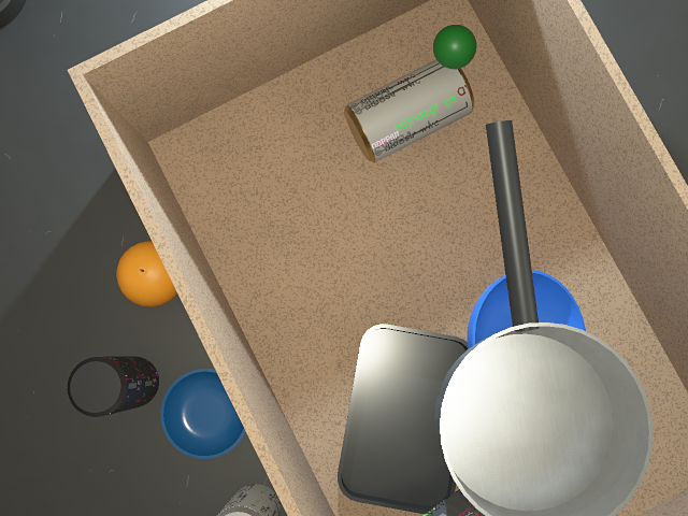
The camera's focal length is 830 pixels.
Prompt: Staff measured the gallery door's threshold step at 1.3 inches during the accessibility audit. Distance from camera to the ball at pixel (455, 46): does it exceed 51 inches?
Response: No.

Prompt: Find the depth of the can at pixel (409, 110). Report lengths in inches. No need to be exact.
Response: 33

